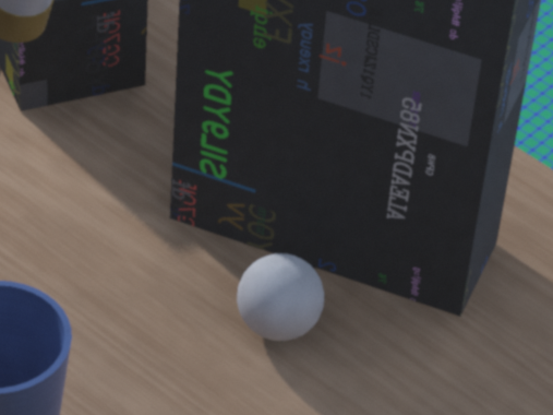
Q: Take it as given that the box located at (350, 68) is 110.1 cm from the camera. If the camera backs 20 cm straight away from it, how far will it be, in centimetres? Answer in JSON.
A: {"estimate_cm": 130.1}
